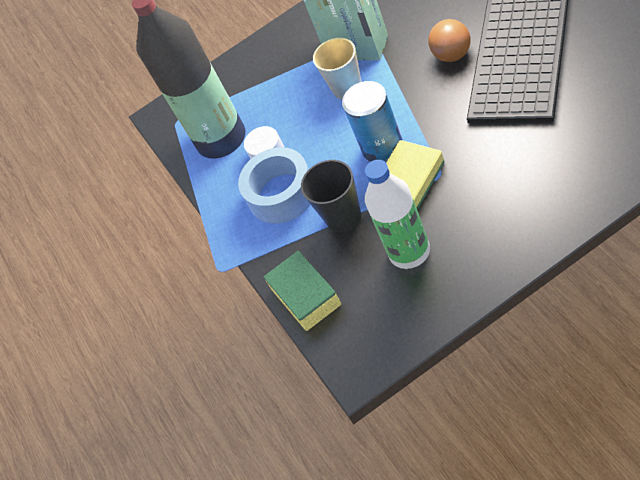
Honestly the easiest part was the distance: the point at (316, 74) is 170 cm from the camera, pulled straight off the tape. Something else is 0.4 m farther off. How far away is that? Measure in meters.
2.1 m
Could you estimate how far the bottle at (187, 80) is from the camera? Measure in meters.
1.52 m
